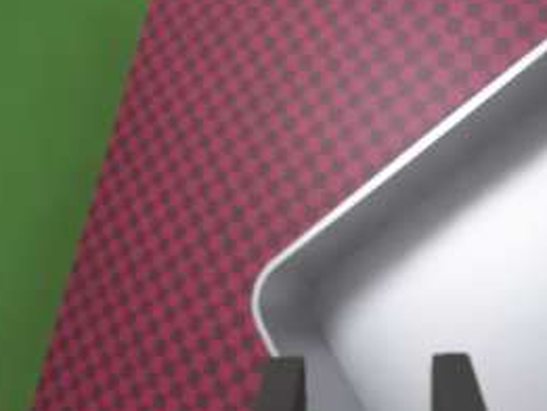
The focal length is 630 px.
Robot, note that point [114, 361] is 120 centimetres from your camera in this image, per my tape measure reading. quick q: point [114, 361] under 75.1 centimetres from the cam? no
